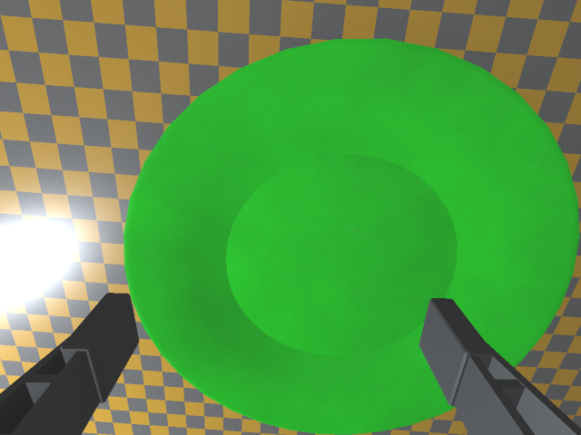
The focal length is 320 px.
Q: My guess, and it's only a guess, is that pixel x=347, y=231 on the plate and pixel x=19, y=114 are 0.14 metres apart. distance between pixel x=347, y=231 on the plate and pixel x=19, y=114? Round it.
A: 0.18 metres
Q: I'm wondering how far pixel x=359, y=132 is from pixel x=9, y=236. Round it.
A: 0.21 metres
